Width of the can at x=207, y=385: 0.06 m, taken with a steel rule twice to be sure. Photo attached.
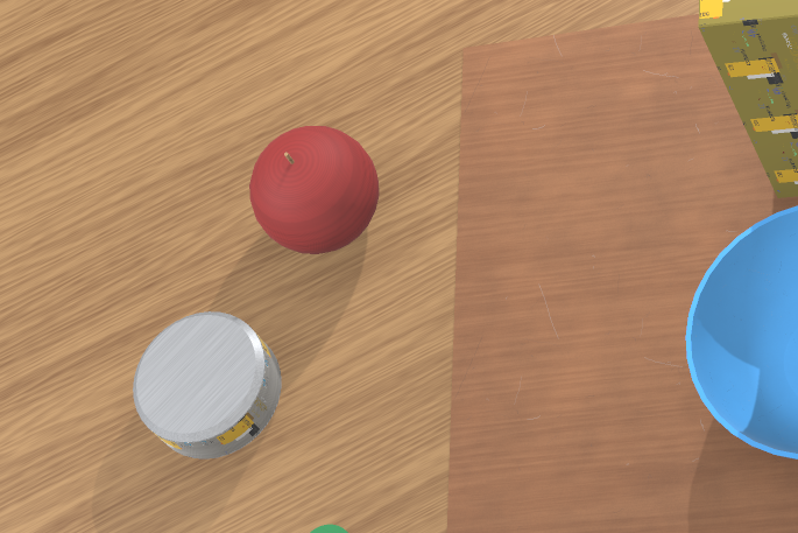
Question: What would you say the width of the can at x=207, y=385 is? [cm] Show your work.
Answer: Real size = 6.0 cm (given)
Answer: 6.0 cm
